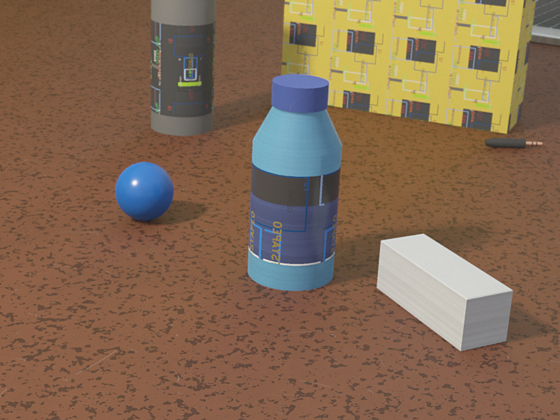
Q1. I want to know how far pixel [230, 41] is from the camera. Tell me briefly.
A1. 117.3 centimeters, roughly.

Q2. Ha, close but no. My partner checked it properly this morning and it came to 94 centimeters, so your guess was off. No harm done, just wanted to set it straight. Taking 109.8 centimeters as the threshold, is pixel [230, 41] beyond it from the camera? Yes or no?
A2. No

